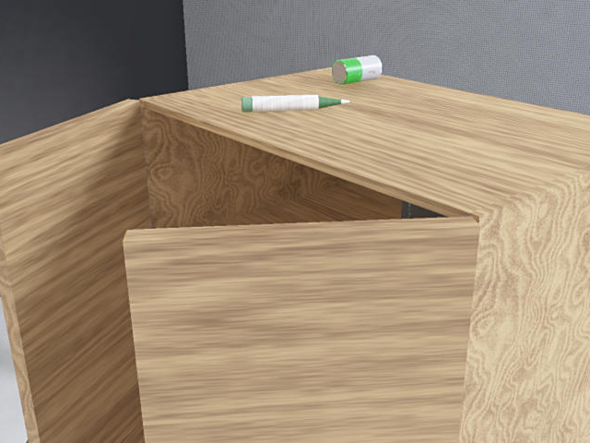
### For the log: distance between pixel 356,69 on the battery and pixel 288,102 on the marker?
141 millimetres

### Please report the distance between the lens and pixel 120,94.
3919 millimetres

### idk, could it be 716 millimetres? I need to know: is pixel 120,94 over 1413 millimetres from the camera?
yes

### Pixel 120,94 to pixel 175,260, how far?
3726 millimetres

